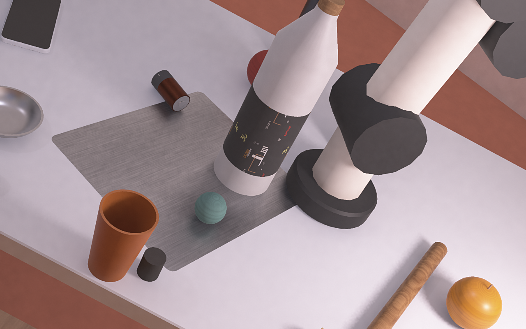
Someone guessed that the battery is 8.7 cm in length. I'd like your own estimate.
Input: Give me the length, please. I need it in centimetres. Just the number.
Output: 6.9
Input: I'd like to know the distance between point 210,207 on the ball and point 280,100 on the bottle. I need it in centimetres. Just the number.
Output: 16.6
